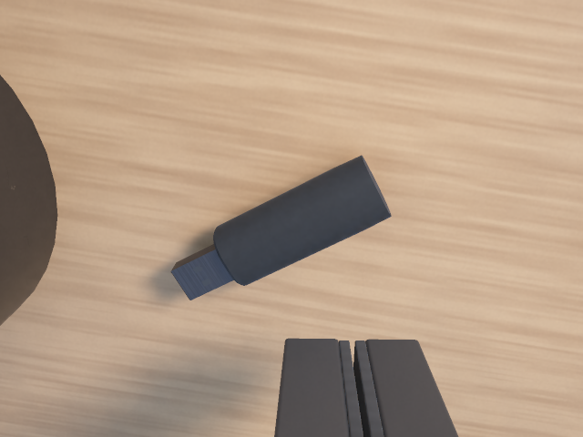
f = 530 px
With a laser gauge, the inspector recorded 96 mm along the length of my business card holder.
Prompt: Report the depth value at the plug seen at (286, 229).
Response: 107 mm.

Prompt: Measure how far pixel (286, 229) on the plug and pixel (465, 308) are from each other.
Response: 49 mm.

